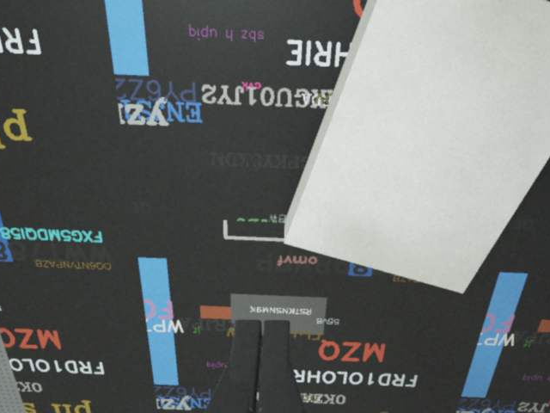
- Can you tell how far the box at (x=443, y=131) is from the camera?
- 13.4 inches, roughly.
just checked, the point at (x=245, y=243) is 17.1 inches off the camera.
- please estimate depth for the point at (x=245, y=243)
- The depth is 17.1 inches.
